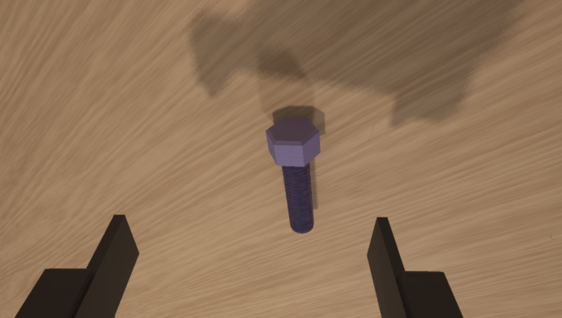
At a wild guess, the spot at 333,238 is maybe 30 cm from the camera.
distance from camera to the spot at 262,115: 19.3 cm
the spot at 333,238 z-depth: 24.9 cm
